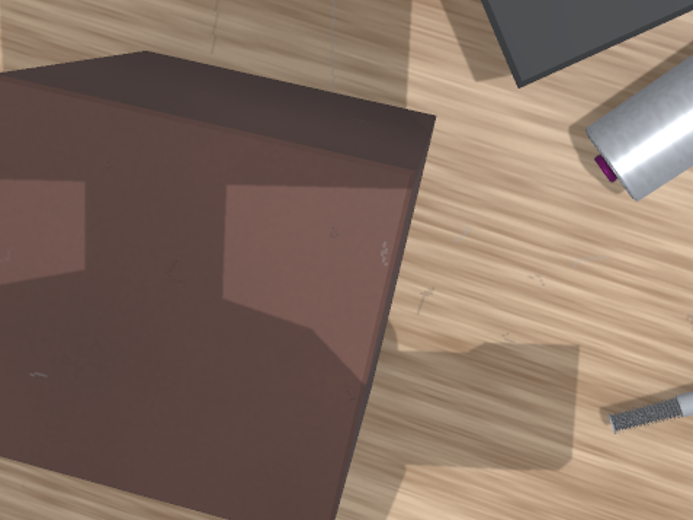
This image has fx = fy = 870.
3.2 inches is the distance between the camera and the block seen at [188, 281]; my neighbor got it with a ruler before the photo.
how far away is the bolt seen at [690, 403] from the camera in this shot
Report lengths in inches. Roughly 4.5 inches
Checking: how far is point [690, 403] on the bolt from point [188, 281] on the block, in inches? Roughly 2.8 inches
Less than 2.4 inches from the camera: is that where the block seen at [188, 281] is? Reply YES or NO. NO
